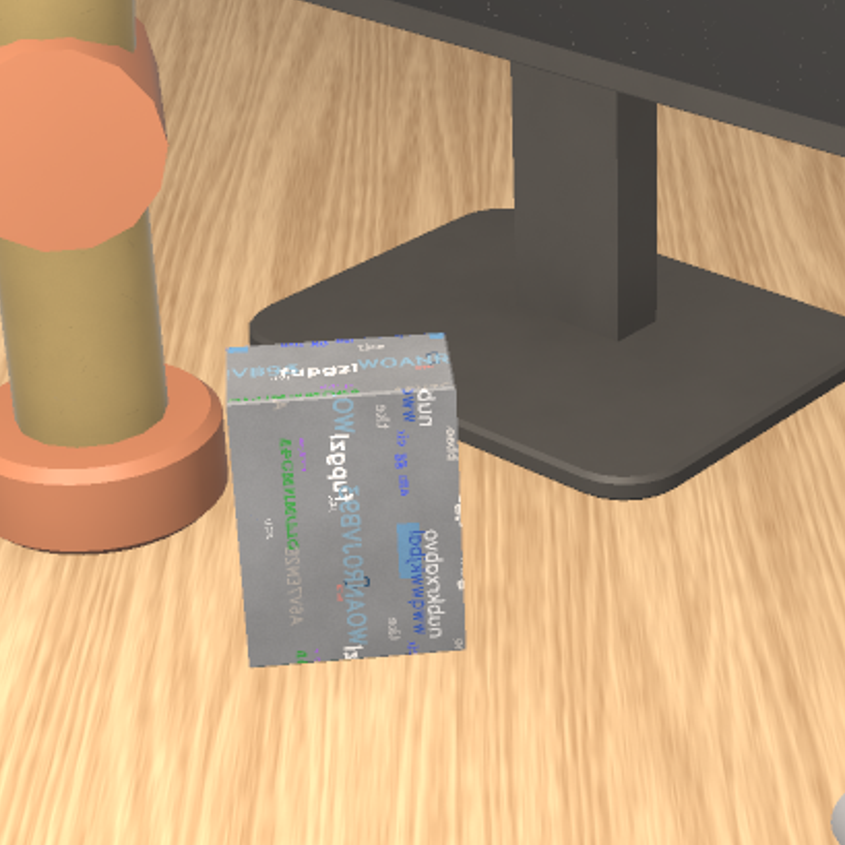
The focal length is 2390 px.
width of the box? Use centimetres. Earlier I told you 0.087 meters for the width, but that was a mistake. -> 7 cm
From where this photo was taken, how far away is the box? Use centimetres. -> 75.9 cm
